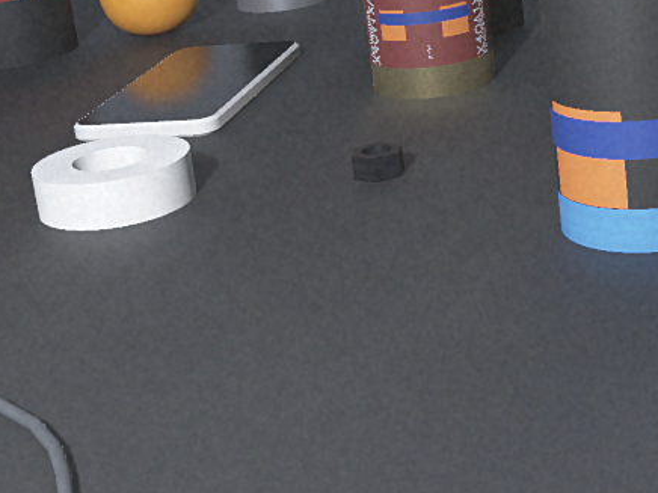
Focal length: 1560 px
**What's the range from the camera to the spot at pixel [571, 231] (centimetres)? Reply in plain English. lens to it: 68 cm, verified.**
The stated value is 68 cm.

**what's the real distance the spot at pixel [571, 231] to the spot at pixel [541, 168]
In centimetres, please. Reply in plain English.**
10.6 cm

